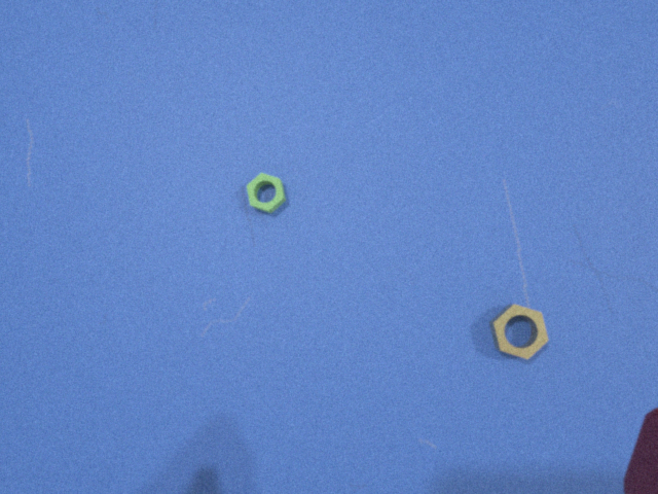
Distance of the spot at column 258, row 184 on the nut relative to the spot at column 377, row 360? 60 millimeters.
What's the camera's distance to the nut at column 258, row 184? 173 millimeters.
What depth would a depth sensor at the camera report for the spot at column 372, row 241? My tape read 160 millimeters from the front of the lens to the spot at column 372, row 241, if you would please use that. 160 millimeters.
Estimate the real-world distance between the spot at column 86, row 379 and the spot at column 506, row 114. 131 millimeters.
